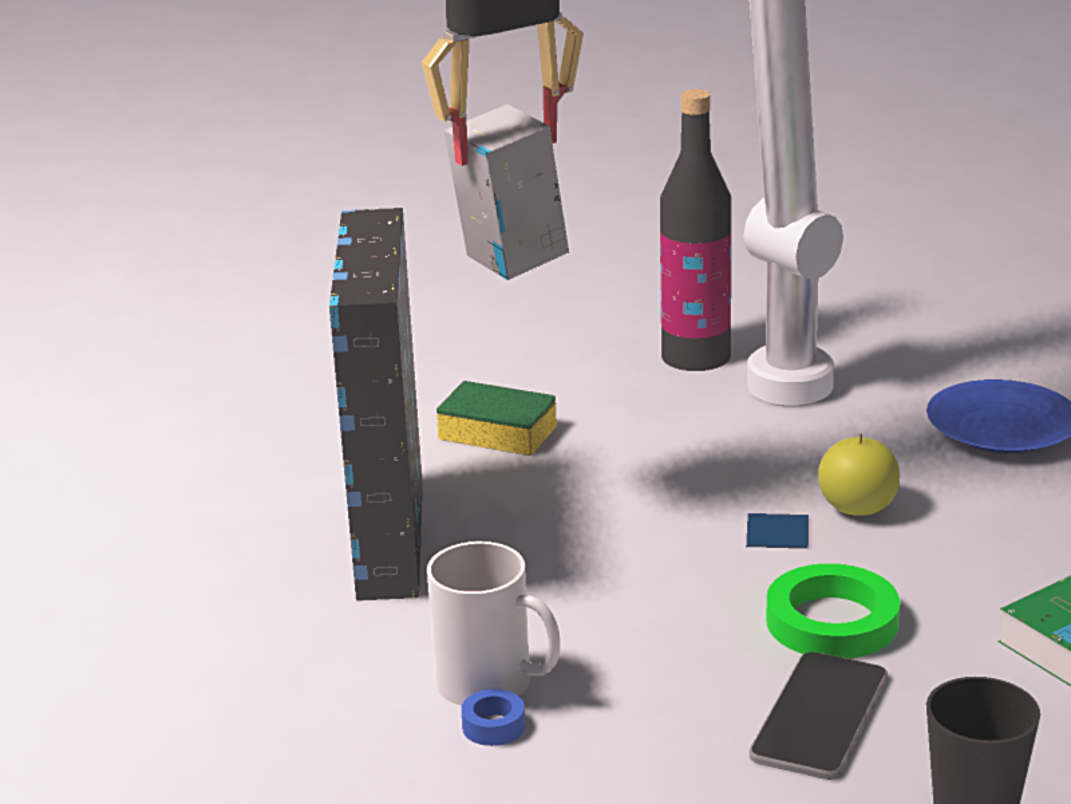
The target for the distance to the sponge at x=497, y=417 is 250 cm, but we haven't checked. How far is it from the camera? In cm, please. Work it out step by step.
Actual size ~ 12.2 cm
Edges: (437, 408), (554, 427)
Apparent size = sqrt((554 - 437)**2 + (427 - 408)**2) = 119 px
Focal length ~ 2080 px
Distance = focal length * actual size / apparent size = 2080 * 12.2 / 119 = 213.2 cm
